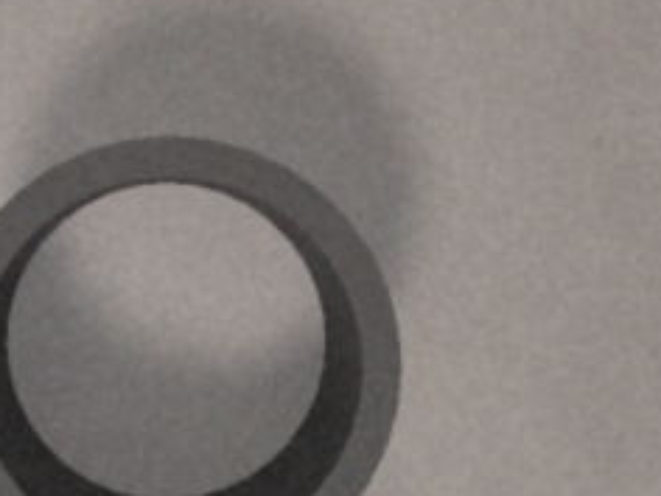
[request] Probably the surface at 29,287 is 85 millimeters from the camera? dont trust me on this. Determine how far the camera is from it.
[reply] Somewhere near 259 millimeters.
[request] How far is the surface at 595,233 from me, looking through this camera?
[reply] 280 millimeters from the camera.
